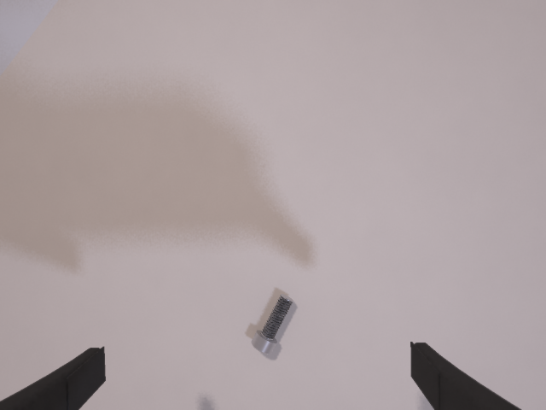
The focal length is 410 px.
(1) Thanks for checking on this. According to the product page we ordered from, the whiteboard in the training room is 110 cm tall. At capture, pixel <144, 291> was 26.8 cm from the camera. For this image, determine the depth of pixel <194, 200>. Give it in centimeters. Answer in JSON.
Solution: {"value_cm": 26.7}
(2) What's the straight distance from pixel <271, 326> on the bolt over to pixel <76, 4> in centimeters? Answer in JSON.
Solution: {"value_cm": 24.5}
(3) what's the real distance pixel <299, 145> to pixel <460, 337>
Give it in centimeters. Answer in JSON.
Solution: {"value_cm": 16.3}
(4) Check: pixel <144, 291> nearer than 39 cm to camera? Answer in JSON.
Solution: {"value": true}
